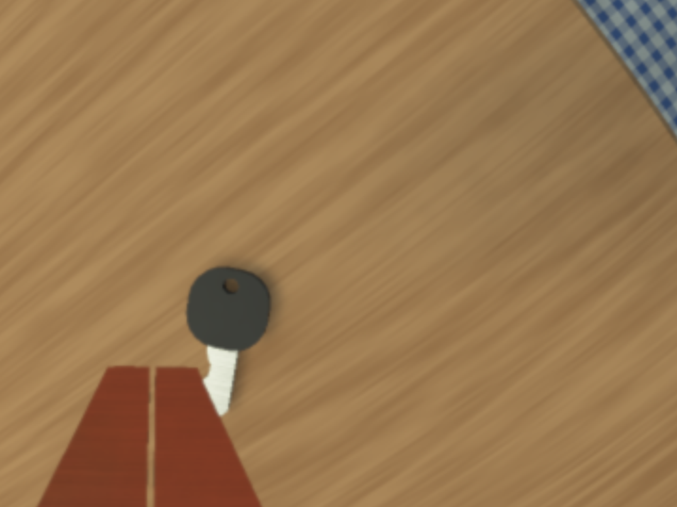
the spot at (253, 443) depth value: 20.5 centimeters
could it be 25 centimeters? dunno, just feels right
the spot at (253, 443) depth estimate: 20.5 centimeters
